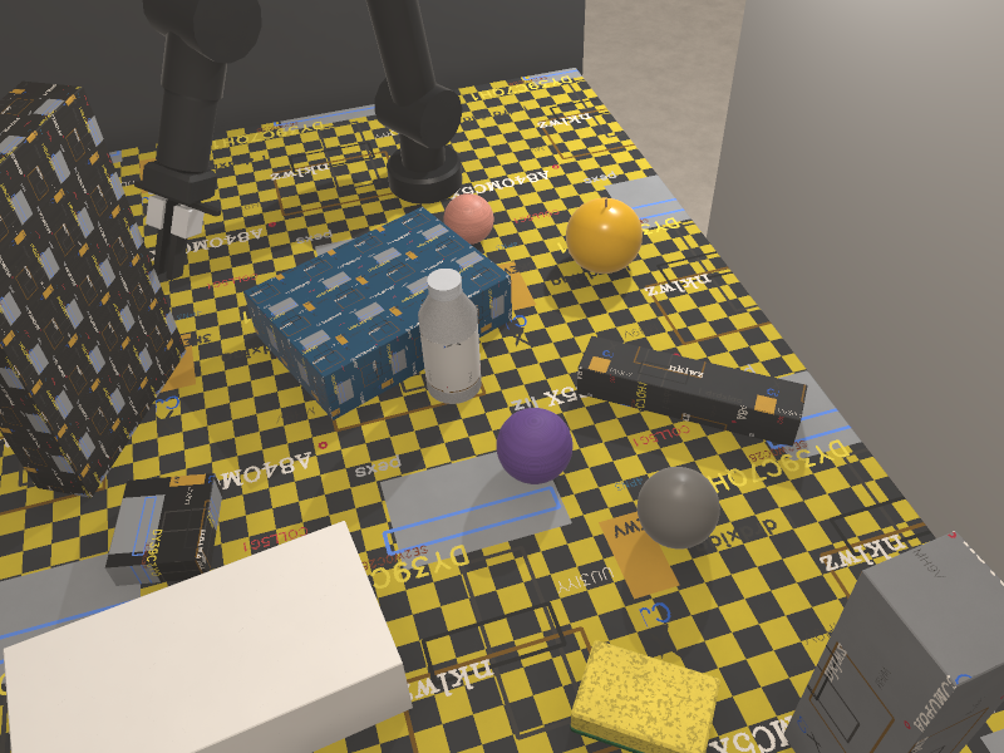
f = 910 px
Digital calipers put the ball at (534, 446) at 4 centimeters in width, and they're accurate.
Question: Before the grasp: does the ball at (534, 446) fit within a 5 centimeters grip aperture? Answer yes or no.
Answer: yes

